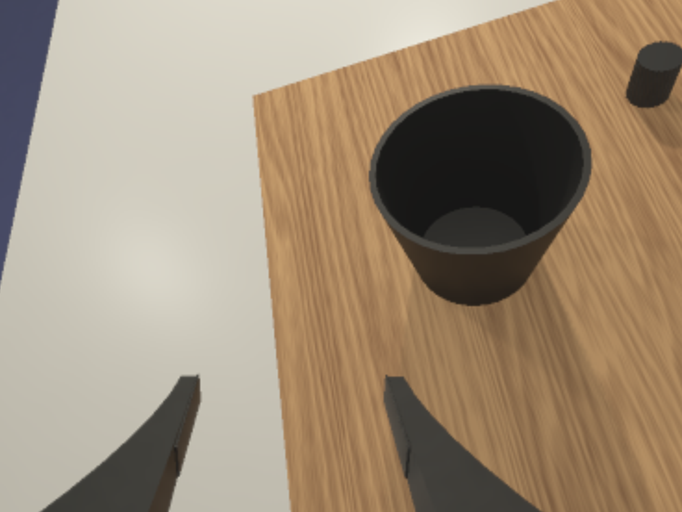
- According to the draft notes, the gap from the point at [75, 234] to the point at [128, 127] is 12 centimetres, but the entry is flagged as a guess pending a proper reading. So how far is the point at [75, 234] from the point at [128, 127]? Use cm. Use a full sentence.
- Going straight from the point at [75, 234] to the point at [128, 127] covers 10.2 cm.
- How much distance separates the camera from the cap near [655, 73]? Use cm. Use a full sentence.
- The cap near [655, 73] sits 31.2 cm from the camera.
